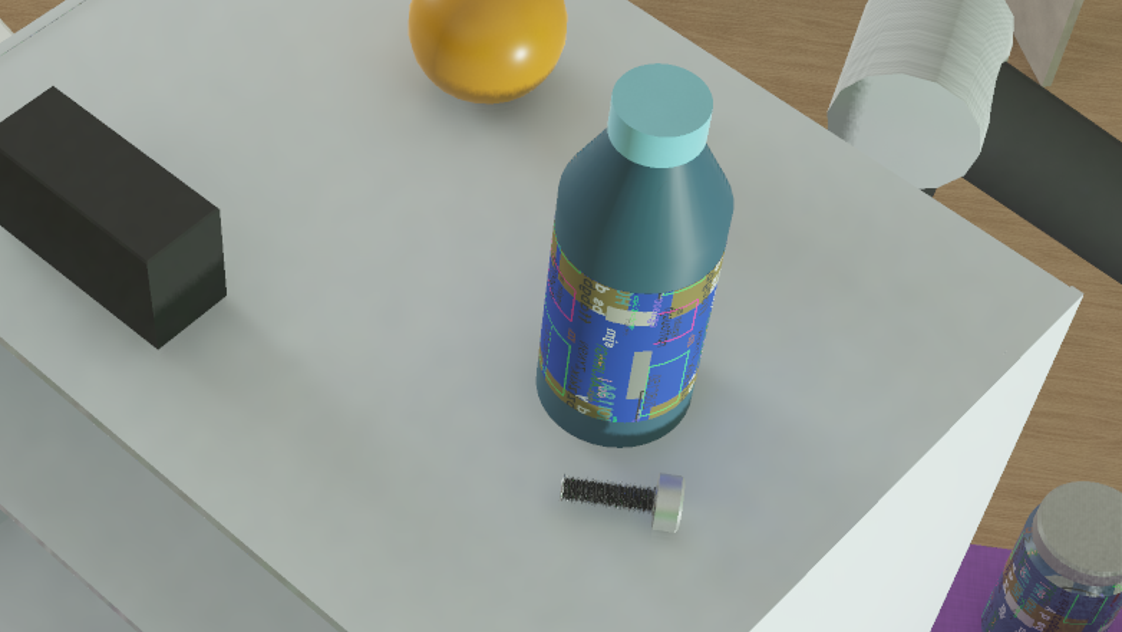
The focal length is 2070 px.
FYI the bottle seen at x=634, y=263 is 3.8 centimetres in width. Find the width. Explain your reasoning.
Real size ≈ 3.8 cm (given)
There's nothing to calculate: the width is 3.8 cm.
